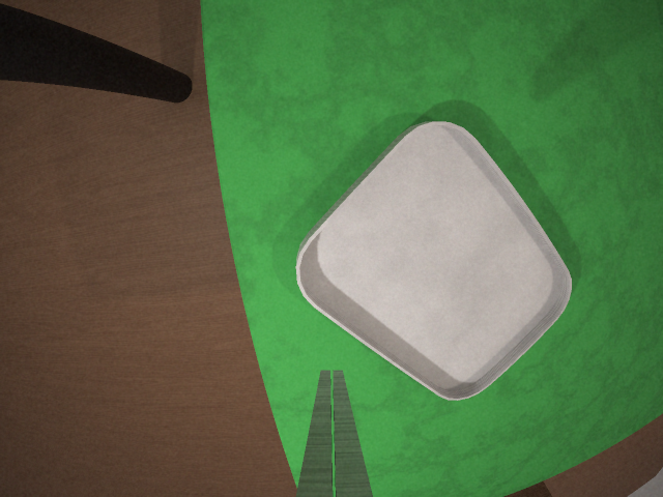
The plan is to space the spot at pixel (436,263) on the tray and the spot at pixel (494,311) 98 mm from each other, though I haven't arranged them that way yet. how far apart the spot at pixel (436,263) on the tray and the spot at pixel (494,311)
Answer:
about 75 mm
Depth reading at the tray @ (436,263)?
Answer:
about 242 mm
